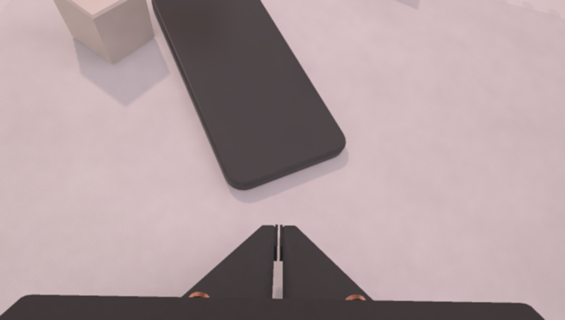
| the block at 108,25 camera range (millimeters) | 158 |
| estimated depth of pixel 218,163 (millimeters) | 159 |
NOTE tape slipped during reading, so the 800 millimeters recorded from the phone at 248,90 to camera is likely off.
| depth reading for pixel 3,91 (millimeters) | 157 |
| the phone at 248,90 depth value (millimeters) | 176 |
